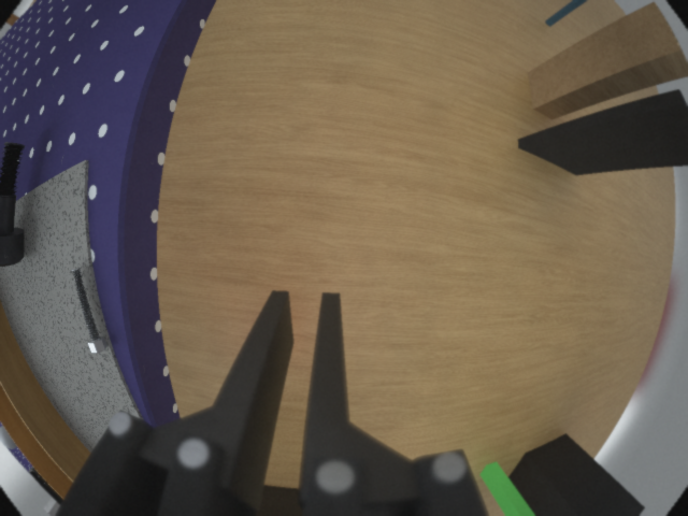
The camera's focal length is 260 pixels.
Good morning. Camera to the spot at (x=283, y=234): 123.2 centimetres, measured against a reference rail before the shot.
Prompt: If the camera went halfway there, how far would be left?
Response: 61.6 centimetres.

